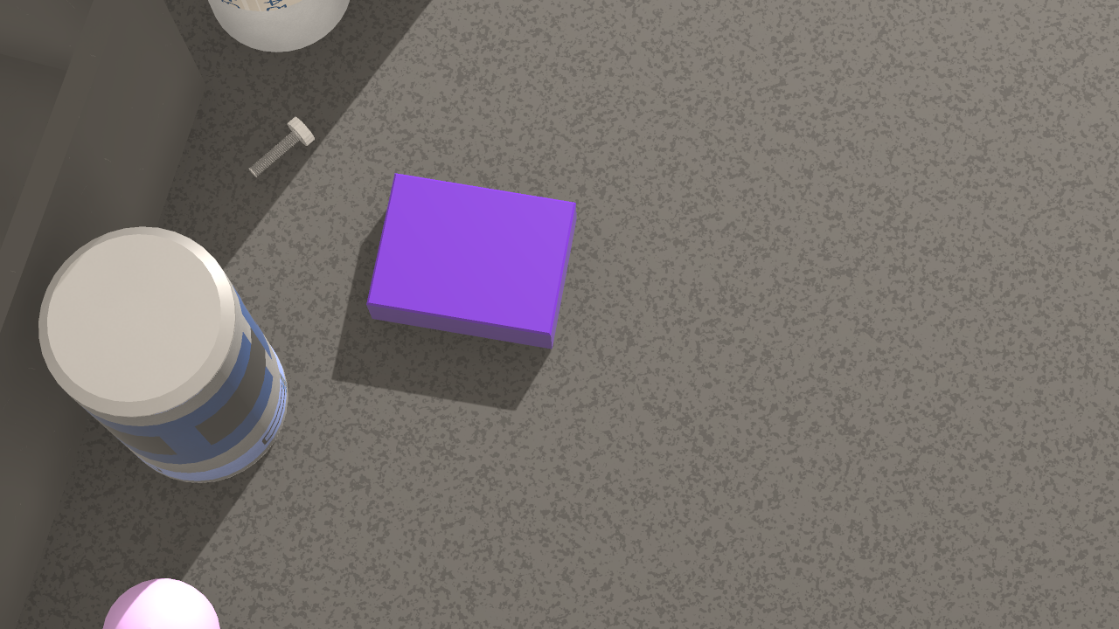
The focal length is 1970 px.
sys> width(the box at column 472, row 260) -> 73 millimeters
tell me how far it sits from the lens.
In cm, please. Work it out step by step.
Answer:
True size ≈ 7.3 cm (from the question)
Endpoints: (380, 244), (565, 276)
Size in pixels = √((565 − 380)² + (276 − 244)²) = 188 px
Distance = focal length × true size / size in pixels = 1970 × 7.3 / 188 = 76.5 cm
